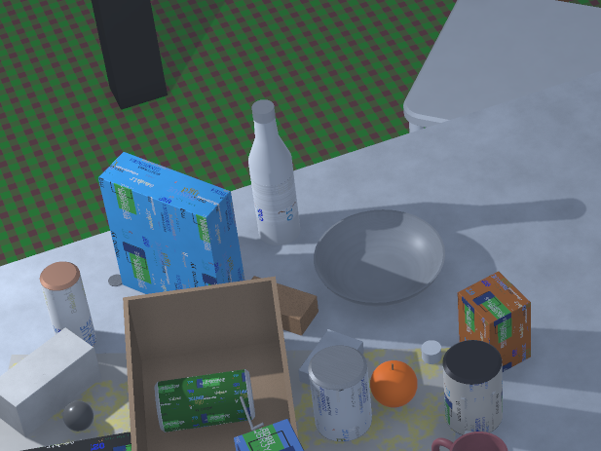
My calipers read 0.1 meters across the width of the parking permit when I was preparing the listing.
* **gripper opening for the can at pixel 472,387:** 0.07 meters.
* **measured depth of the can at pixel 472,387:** 2.26 meters.
